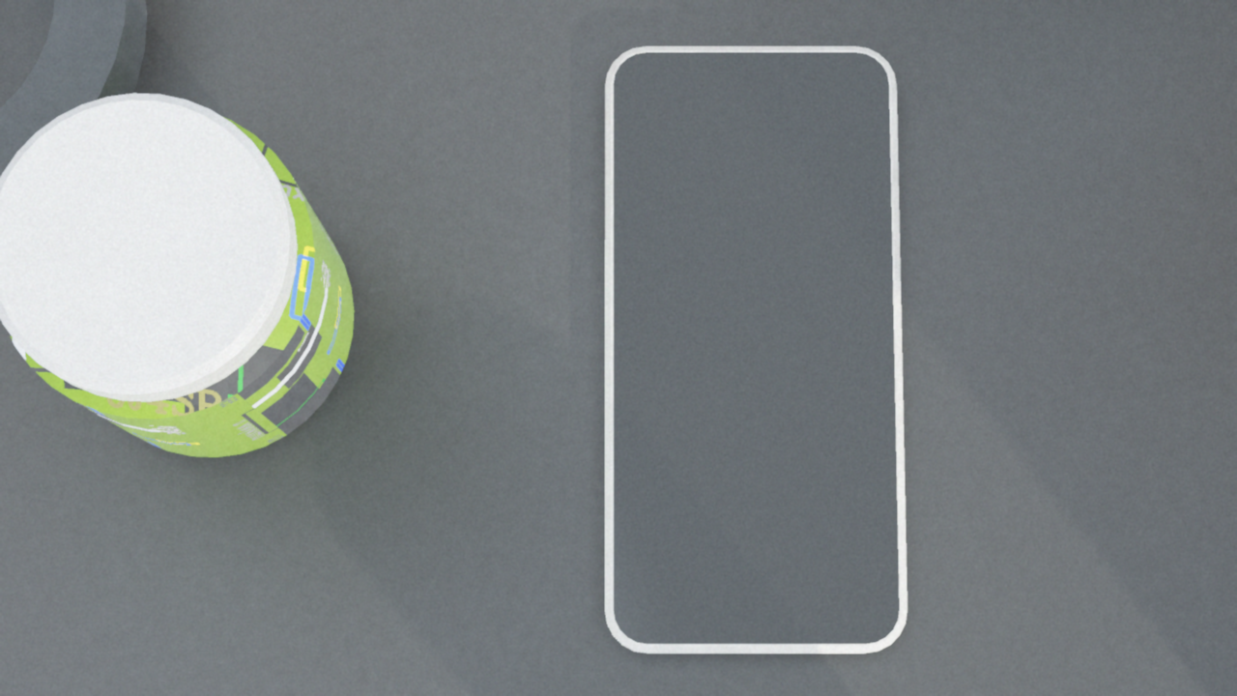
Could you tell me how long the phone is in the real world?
151 mm.
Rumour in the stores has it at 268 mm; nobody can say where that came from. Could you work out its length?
151 mm.
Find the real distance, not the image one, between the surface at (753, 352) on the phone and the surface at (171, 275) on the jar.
155 mm.
